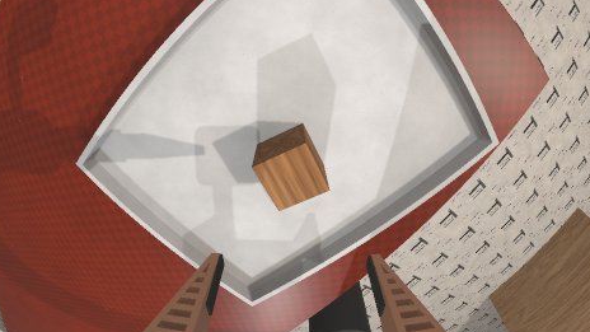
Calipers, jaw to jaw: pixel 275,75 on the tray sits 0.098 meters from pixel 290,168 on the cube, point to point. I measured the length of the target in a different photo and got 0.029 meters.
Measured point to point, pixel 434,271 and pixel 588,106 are 1.605 meters apart.
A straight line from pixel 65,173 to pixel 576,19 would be 2.287 meters long.
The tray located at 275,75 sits 0.298 meters from the camera.
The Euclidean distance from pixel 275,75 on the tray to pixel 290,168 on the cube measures 0.098 meters.
